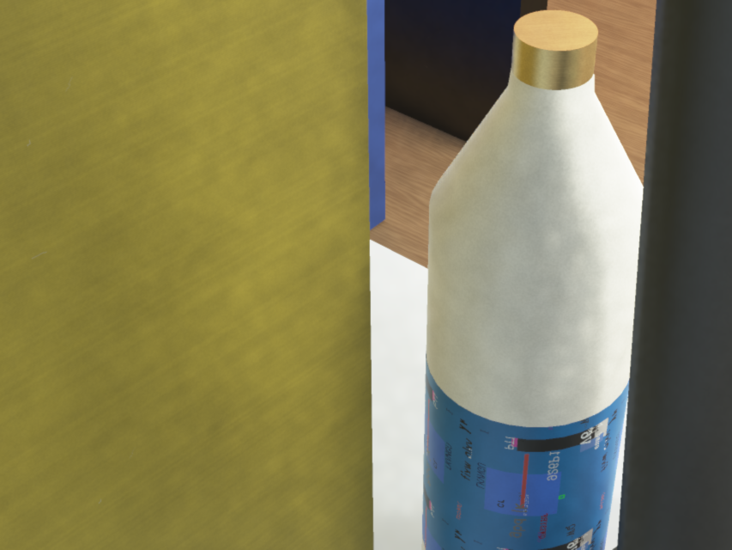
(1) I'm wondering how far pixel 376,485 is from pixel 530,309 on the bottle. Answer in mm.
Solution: About 250 millimetres
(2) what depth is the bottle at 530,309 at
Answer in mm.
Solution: About 511 millimetres
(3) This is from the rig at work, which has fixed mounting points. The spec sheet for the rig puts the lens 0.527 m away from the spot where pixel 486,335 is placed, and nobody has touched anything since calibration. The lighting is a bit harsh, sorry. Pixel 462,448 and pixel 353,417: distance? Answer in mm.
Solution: About 51 millimetres
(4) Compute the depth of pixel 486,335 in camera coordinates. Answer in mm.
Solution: 527 millimetres
